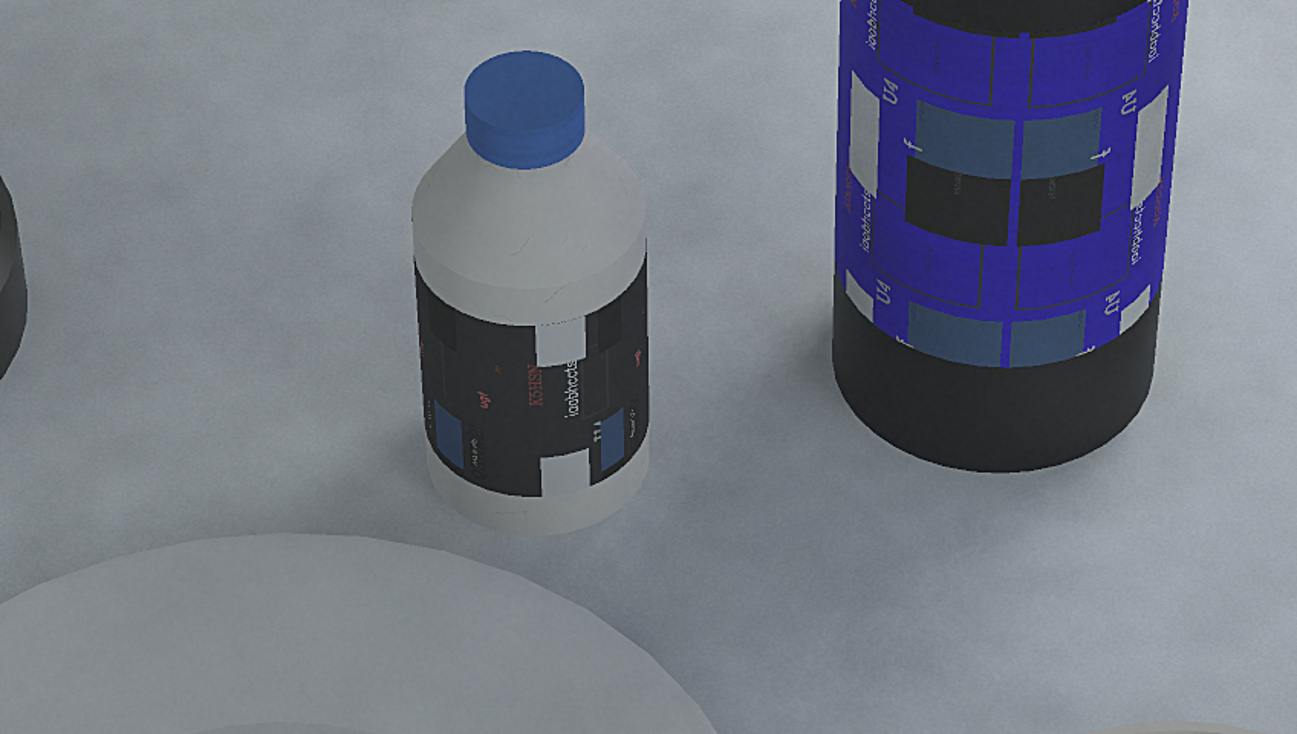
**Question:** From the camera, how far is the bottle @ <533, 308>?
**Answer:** 116.4 cm.

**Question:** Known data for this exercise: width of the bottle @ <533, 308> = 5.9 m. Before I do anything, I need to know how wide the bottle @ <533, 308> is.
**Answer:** 5.9 m can't be right. It looks like about 5.9 cm.

